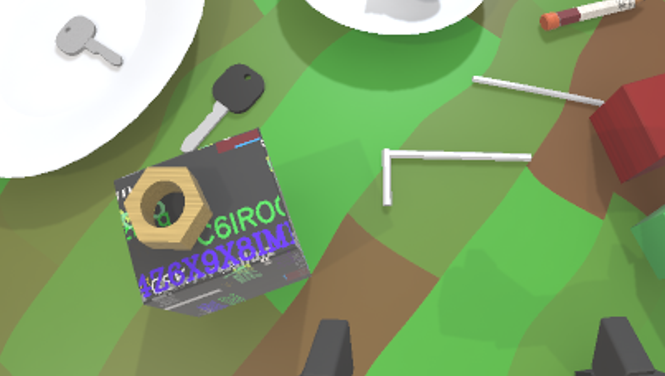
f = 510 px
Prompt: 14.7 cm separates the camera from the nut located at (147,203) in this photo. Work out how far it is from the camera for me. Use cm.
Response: 14.7 cm.

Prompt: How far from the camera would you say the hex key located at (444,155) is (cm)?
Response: About 22.1 cm.

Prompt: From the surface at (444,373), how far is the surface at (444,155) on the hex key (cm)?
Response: About 9.3 cm.

